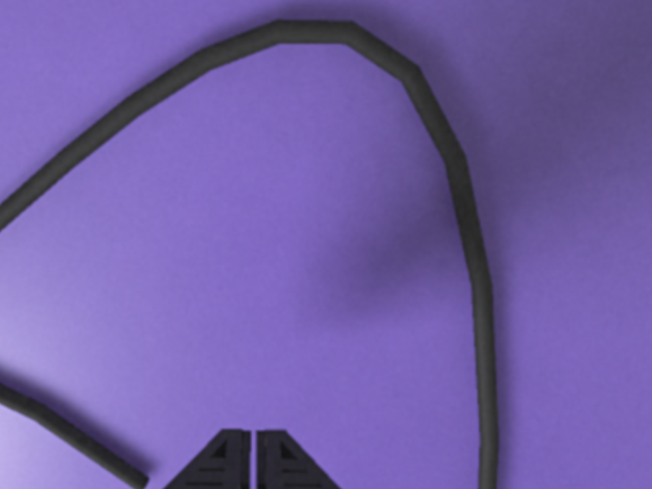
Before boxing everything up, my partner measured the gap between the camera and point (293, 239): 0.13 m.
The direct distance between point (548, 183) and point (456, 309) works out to 0.03 m.
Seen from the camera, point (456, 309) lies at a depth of 0.139 m.
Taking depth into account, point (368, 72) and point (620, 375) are 0.085 m apart.
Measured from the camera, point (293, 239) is 0.13 m away.
